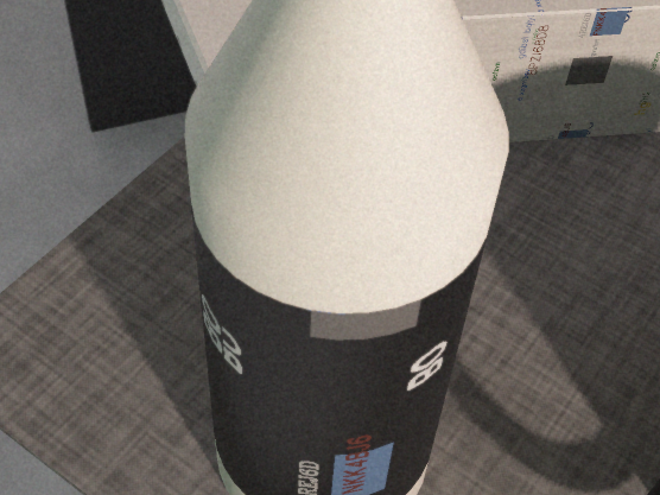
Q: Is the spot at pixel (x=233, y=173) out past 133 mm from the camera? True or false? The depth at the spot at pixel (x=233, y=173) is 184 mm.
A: True.
